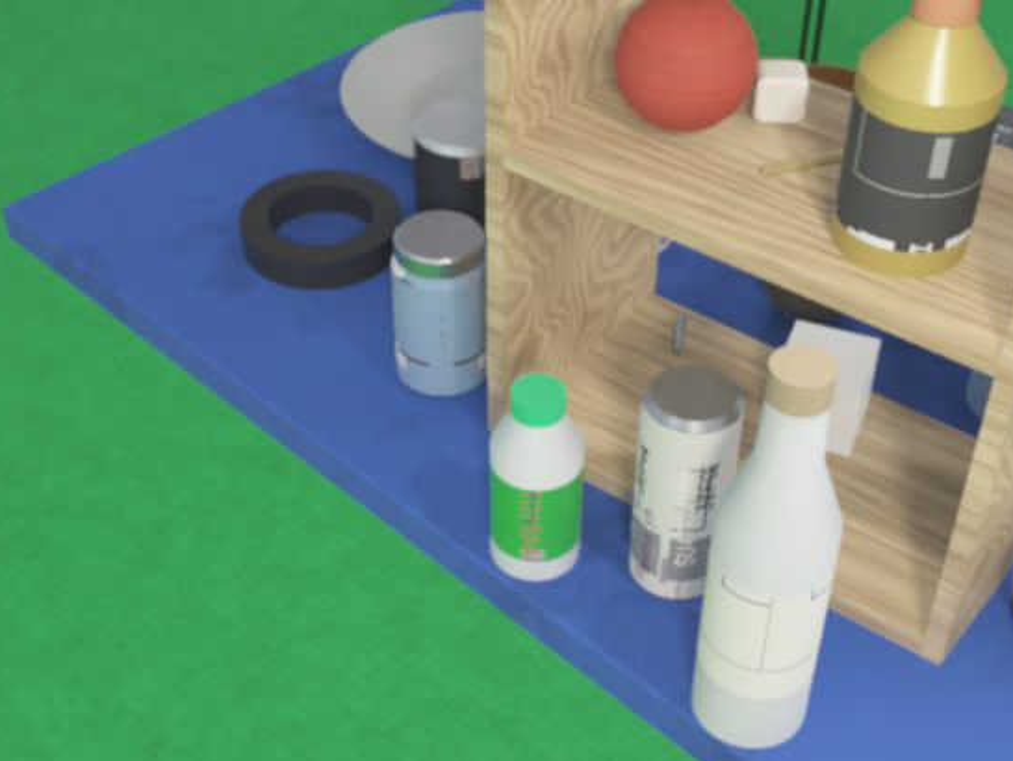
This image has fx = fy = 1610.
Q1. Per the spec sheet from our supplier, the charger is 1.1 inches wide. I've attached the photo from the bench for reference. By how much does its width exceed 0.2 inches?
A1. 0.9 inches

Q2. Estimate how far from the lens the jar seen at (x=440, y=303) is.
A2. Approx. 38.2 inches

